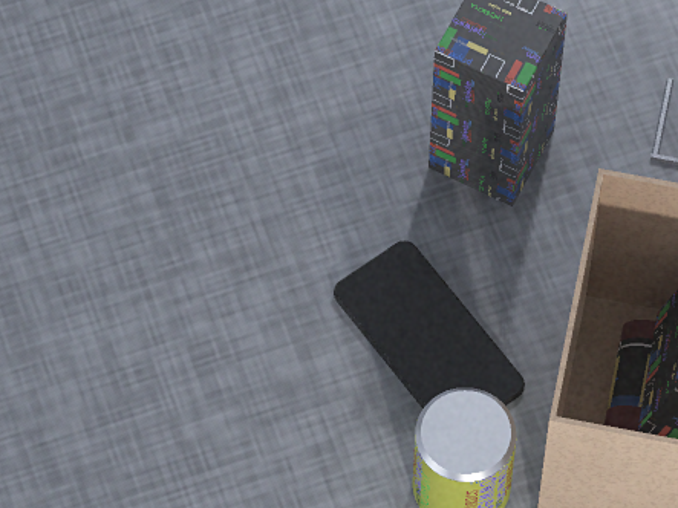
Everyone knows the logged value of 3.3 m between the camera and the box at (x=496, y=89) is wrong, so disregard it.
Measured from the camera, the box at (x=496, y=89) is 3 m away.
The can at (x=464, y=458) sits 3 m from the camera.
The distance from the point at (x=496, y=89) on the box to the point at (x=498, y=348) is 0.2 m.
